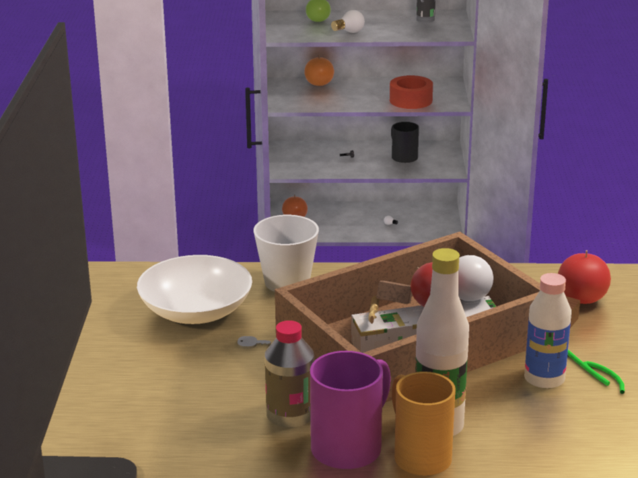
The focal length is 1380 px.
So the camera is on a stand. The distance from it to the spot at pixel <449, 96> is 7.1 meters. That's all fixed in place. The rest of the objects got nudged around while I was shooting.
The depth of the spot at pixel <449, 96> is 7.1 meters.
